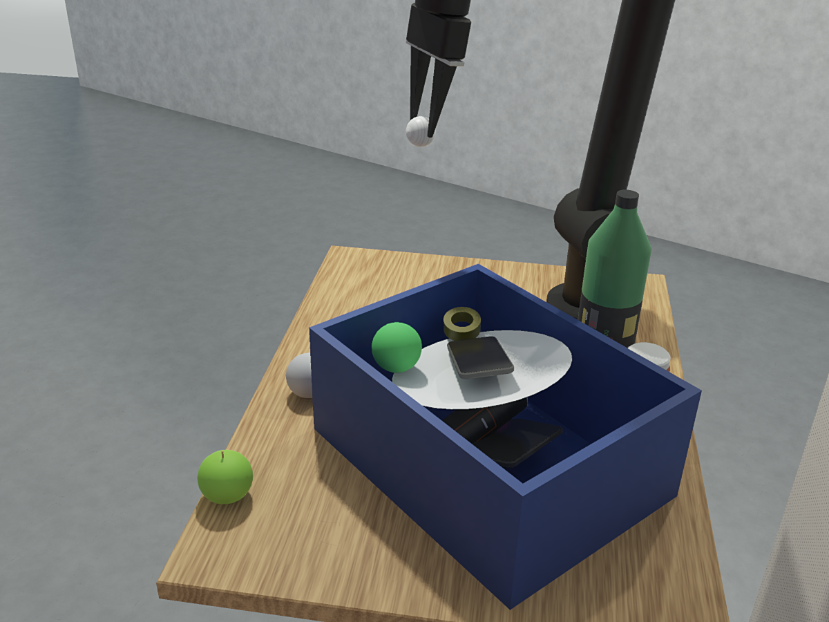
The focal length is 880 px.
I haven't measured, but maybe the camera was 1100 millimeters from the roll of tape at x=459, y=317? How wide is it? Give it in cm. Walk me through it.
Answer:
Depth ≈ 124.3 cm
Opposite edges: (443, 323), (480, 323)
Apparent size = 480 - 443 = 37 px
True size = depth · apparent size / focal length = 124.3 · 37 / 880 = 5.2 cm
